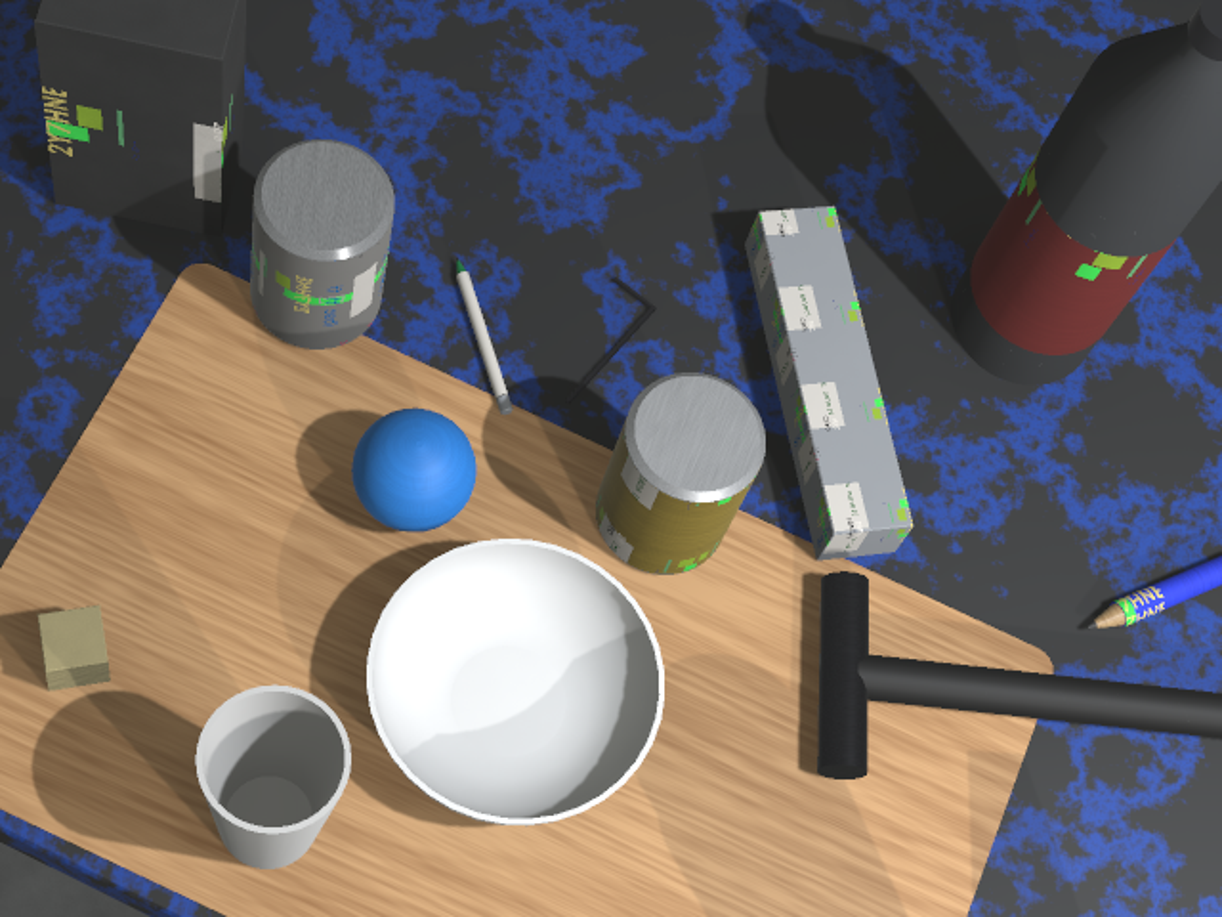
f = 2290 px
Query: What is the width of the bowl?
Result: Roughly 0.154 metres.
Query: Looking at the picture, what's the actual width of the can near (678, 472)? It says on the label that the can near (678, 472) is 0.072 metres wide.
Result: The stated value is 0.072 metres.
